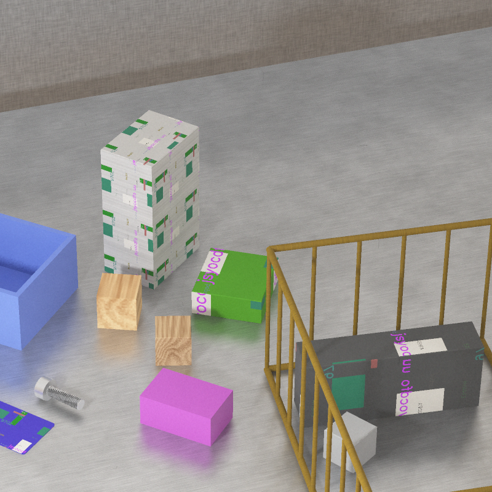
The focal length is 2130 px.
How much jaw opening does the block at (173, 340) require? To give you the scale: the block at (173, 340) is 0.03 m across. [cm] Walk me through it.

Real span ~ 3.0 cm (your figure)
No estimate is needed, so the answer is 3.0 cm.
